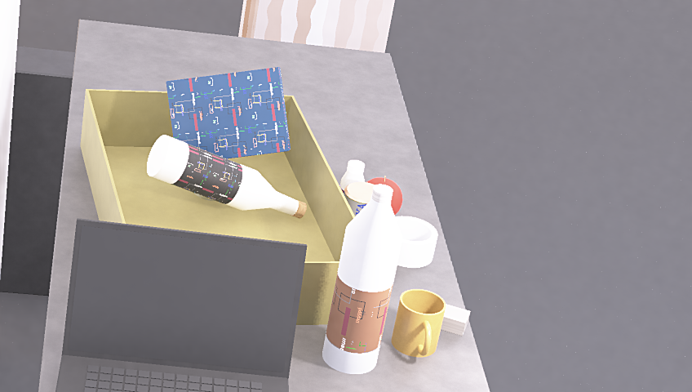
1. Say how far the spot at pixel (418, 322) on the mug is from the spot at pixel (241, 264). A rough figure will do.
33 cm
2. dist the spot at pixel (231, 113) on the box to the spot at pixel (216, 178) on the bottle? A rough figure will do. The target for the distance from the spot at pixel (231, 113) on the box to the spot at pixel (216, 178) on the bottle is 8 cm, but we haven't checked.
16 cm
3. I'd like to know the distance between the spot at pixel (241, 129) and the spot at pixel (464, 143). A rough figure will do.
262 cm
